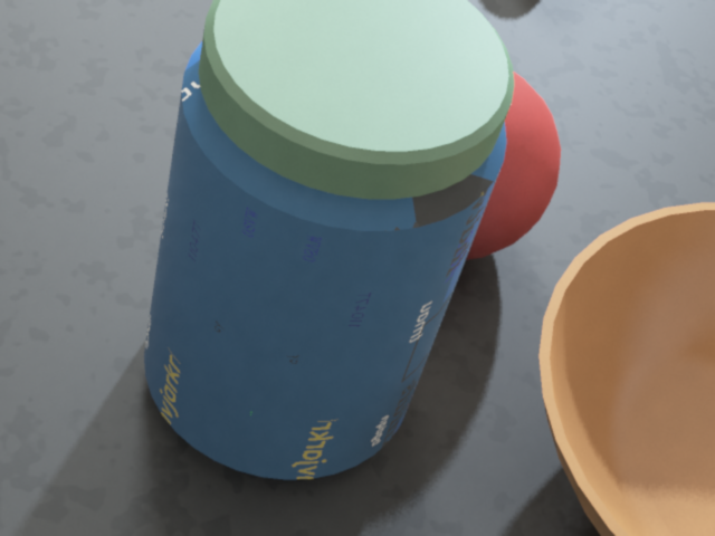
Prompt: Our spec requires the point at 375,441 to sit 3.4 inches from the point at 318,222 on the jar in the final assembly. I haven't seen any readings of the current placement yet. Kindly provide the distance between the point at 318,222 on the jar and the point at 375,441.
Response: 4 inches

